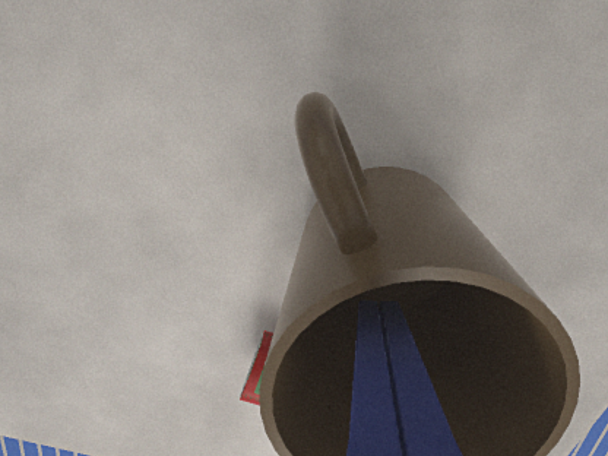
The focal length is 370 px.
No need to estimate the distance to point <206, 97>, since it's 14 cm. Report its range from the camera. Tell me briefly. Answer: Depth: 14 cm.
